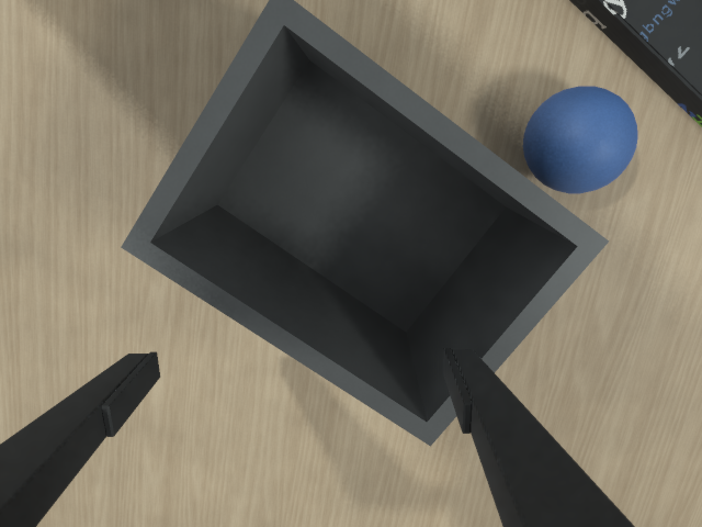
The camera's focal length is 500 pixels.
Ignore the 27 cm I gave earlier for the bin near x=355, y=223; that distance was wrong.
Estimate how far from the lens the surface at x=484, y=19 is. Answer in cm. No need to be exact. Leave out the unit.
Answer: 20
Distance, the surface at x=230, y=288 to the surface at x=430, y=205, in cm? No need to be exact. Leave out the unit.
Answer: 10
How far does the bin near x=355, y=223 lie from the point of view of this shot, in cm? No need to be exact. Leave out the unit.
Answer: 22
